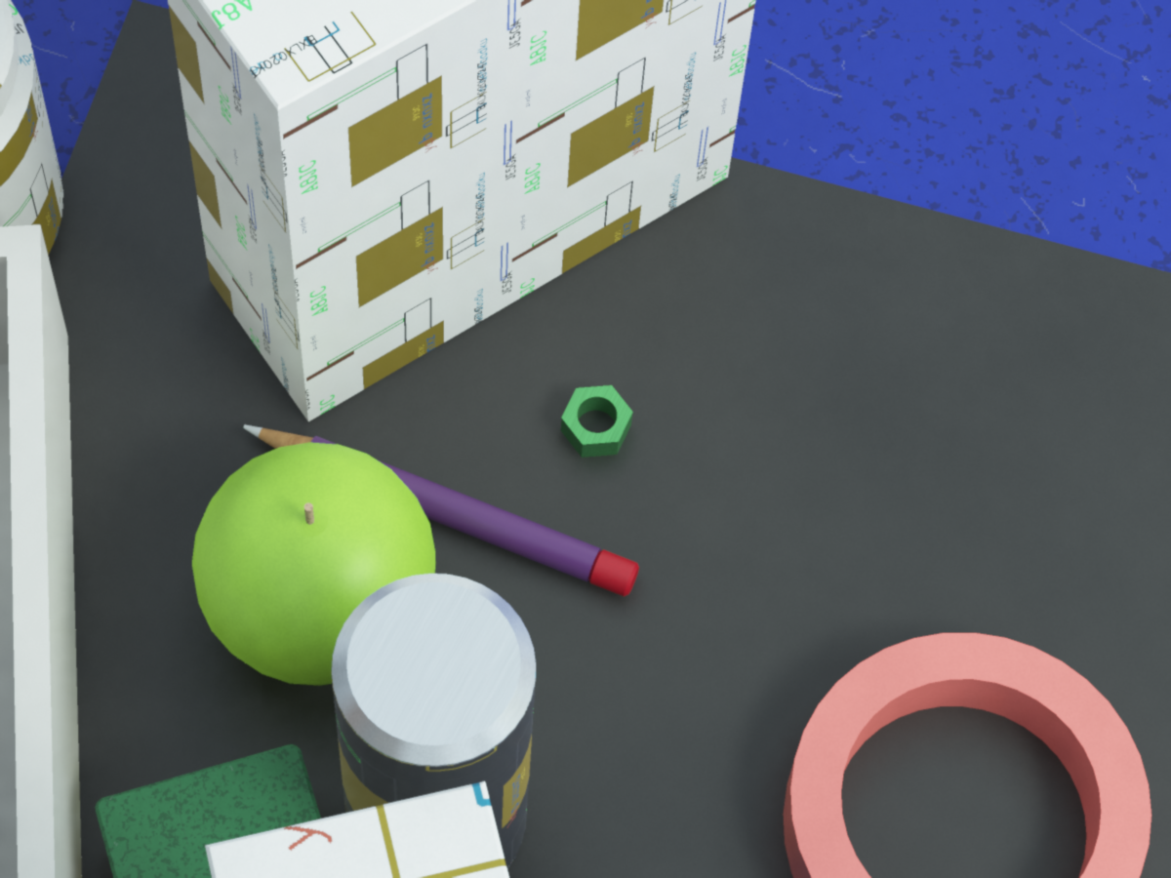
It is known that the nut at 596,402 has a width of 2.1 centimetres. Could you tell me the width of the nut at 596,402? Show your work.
Physical size = 2.1 cm (given)
Answer: 2.1 cm
